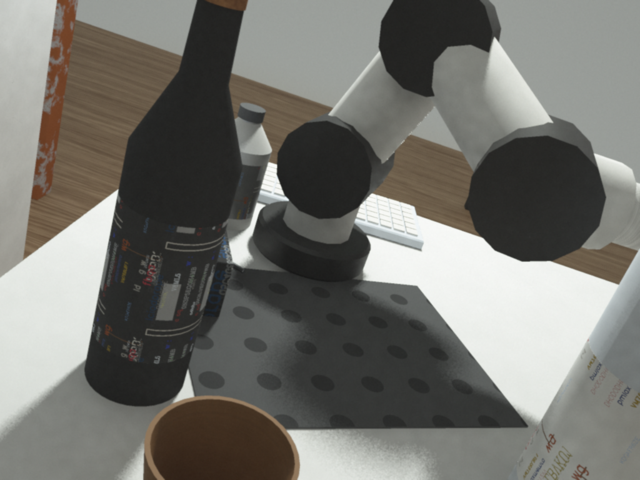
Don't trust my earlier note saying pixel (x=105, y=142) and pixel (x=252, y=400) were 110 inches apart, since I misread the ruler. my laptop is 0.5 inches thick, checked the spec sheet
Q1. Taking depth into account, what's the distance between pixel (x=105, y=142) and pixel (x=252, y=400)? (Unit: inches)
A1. 109.6 inches

